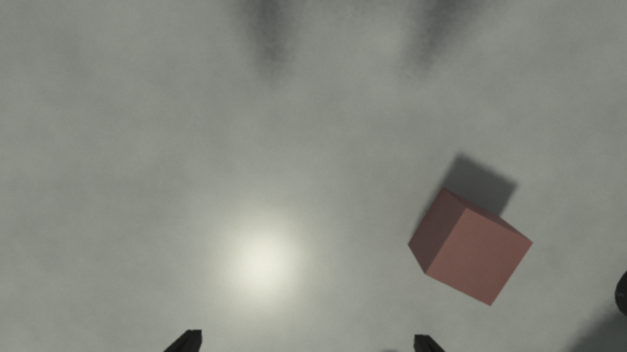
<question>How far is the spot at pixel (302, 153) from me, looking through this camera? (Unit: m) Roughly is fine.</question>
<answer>0.25</answer>
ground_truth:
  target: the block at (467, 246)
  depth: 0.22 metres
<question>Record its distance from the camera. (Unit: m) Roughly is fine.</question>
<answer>0.22</answer>
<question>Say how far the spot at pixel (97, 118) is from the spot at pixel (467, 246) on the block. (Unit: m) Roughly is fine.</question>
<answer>0.2</answer>
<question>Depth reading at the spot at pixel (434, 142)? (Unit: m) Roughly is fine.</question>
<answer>0.25</answer>
